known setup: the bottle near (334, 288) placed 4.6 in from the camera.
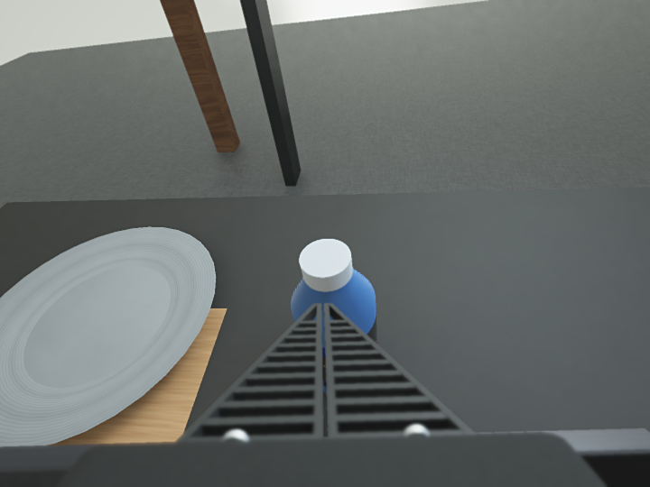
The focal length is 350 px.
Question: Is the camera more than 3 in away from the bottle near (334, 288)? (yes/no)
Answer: Yes.

